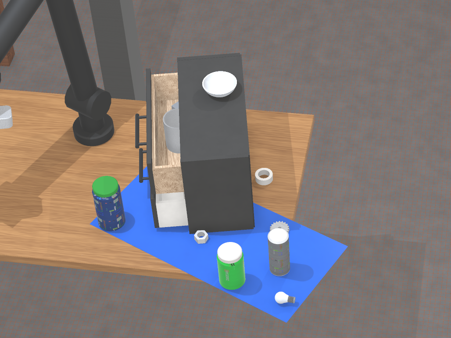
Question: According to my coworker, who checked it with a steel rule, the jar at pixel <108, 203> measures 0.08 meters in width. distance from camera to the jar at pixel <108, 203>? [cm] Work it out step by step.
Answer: Physical size = 8.0 cm (from the question)
Opposite edges: (95, 205), (122, 201)
Size in the image = sqrt((122 - 95)**2 + (205 - 201)**2) = 27 px
Focal length ~ 1320 px
Depth = focal length * physical size / size in the image = 1320 * 8.0 / 27 = 391.1 cm
